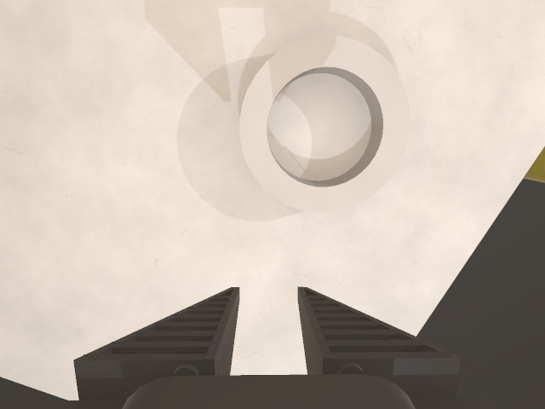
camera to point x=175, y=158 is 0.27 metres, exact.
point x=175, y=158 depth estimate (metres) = 0.27
